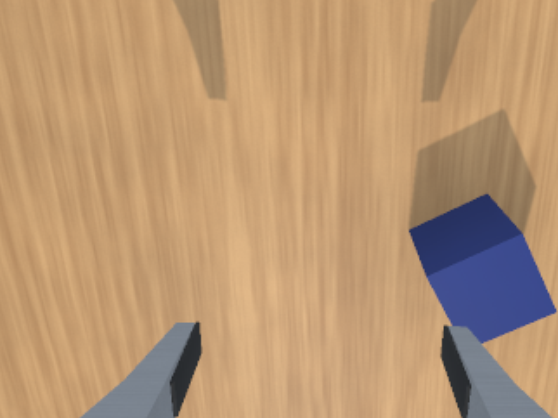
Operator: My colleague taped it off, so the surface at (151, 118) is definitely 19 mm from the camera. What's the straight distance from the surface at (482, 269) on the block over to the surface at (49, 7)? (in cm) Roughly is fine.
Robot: About 19 cm
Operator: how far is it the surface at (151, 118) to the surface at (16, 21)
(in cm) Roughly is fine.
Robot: About 6 cm
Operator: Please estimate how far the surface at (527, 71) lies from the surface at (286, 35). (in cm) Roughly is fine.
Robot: About 10 cm
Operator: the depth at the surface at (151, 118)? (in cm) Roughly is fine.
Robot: About 19 cm, going by the photo. Is 19 mm a typo?
